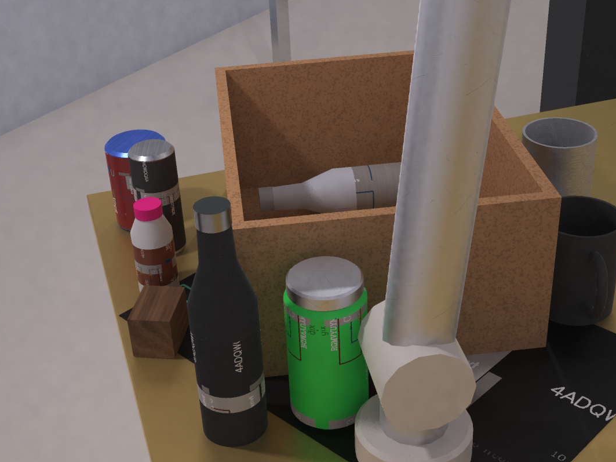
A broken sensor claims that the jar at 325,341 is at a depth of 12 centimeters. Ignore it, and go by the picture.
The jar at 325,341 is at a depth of 80.4 centimeters.
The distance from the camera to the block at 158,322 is 93.9 centimeters.
